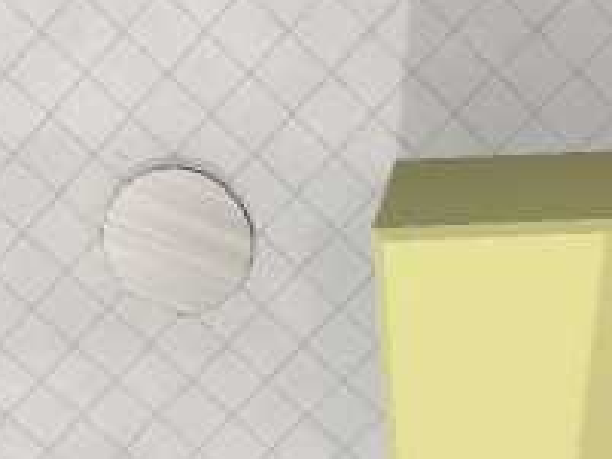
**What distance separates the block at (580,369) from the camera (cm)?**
15.6 centimetres.

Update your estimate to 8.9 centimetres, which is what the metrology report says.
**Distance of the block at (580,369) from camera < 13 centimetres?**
Yes.

